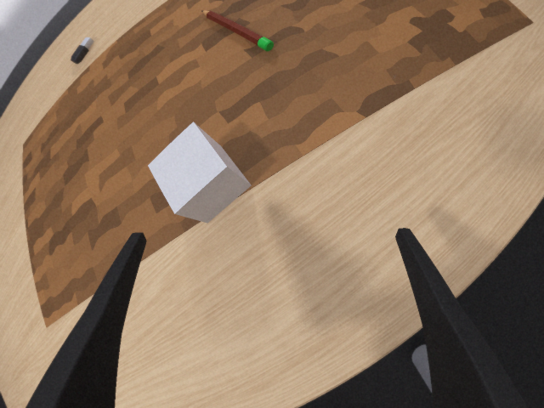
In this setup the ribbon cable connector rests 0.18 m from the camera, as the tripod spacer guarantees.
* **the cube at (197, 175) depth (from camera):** 0.15 m
